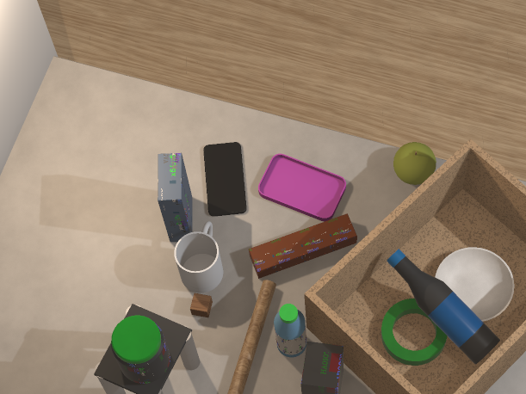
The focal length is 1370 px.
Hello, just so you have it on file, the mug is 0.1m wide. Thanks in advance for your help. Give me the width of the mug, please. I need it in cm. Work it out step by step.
True size ≈ 10.0 cm, as given
Answer: 10.0 cm
